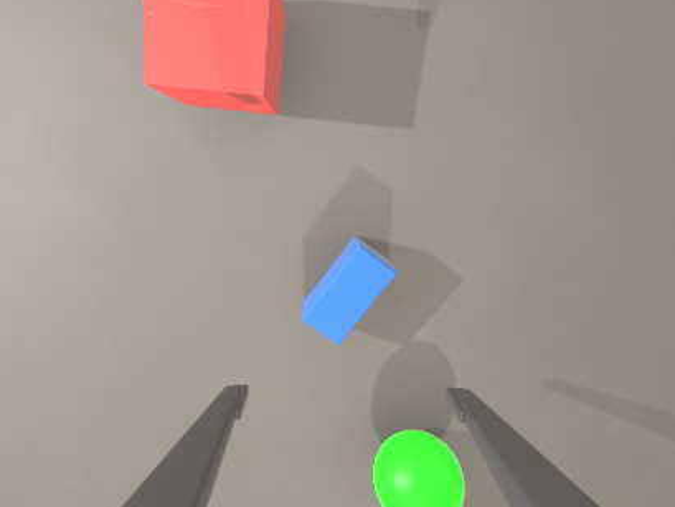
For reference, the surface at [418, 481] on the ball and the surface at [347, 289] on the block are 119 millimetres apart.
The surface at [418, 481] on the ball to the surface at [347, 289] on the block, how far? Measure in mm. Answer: 119 millimetres
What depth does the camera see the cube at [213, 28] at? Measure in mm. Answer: 150 millimetres
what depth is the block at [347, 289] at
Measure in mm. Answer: 201 millimetres
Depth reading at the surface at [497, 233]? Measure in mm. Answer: 230 millimetres
